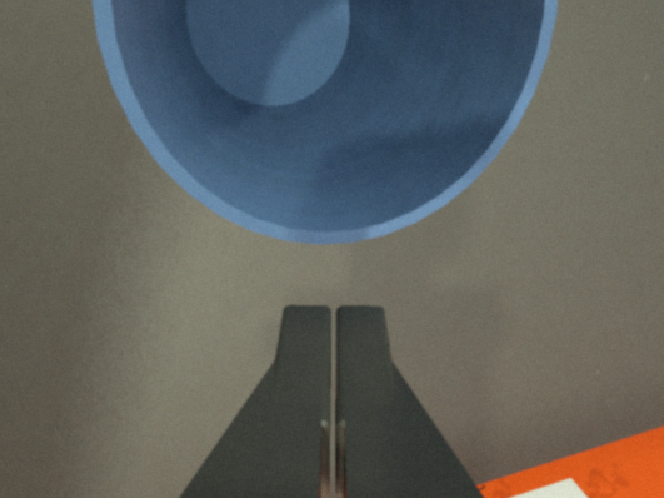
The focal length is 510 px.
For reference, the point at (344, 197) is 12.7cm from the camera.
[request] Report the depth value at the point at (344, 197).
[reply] 12.7cm
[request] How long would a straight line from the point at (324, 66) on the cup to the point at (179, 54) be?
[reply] 5.9cm
